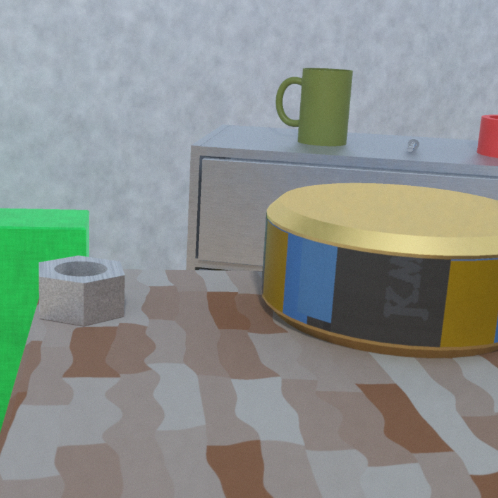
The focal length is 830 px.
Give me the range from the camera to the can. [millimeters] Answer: 222 millimeters
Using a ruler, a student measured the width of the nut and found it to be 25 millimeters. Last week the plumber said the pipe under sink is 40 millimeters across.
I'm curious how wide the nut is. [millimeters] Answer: 25 millimeters
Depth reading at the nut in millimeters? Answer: 240 millimeters
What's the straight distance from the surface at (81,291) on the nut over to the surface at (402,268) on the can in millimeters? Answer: 91 millimeters
